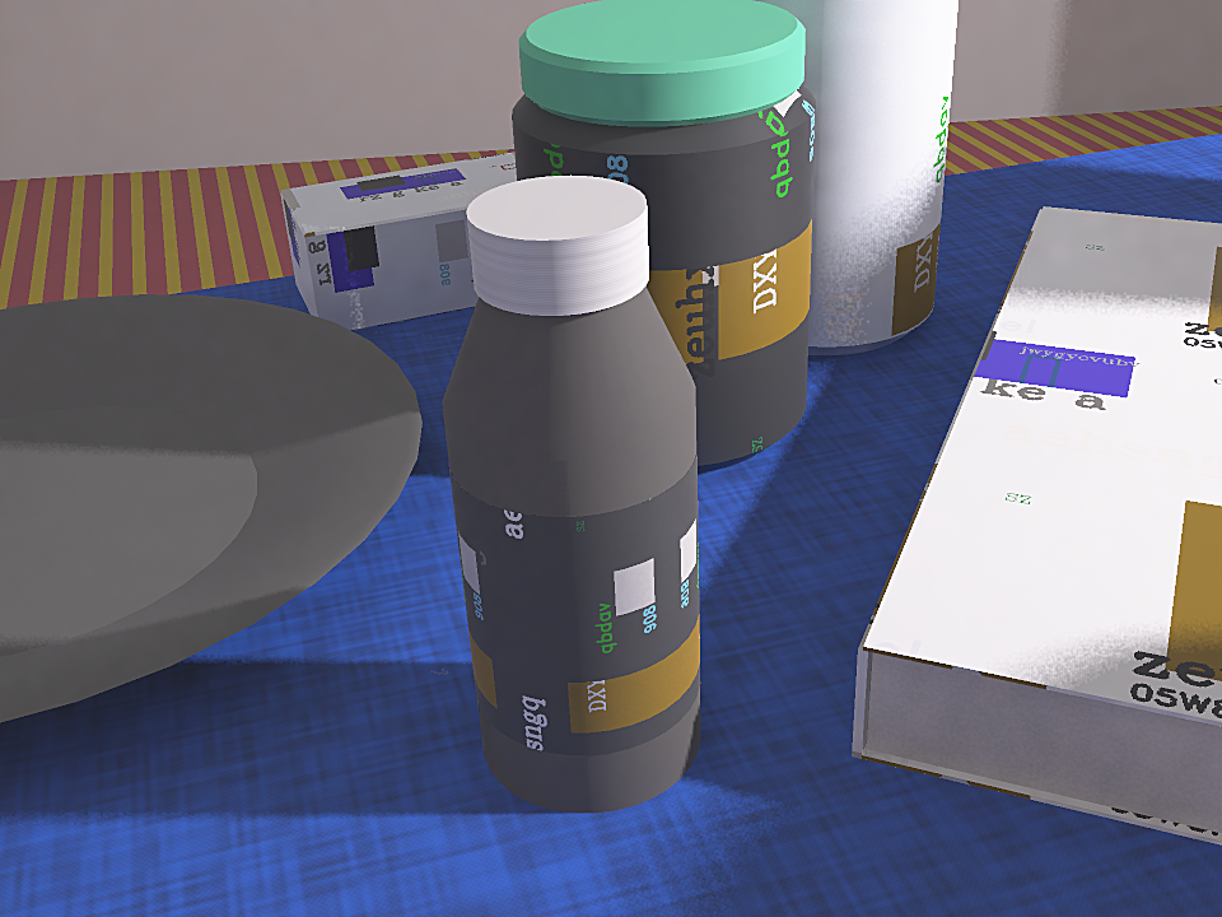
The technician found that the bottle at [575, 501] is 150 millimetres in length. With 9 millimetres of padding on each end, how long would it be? That comes to 168 millimetres.
